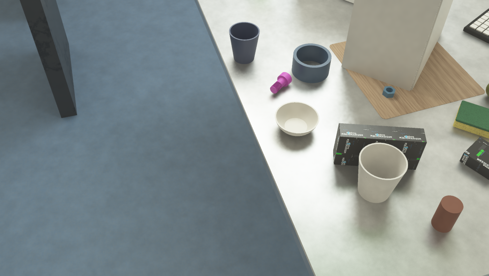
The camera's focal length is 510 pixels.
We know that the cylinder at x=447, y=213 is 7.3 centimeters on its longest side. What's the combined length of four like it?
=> 29.2 centimeters
